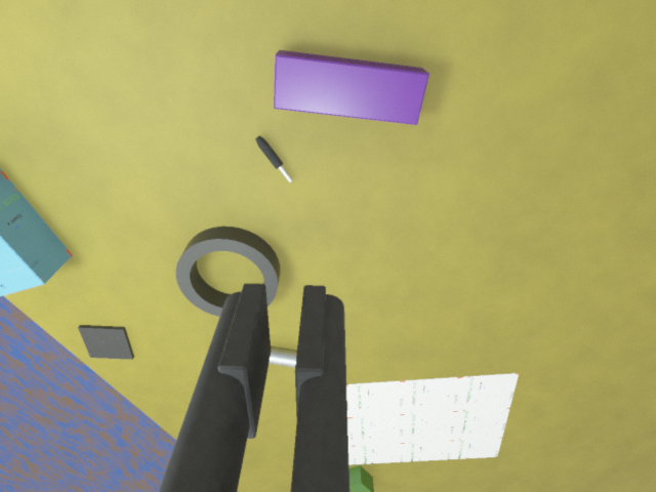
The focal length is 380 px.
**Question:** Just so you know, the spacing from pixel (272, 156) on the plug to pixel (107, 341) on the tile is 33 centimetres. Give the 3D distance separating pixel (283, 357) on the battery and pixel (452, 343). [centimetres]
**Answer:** 21.3

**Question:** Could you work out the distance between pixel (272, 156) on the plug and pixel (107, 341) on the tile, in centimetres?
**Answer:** 33

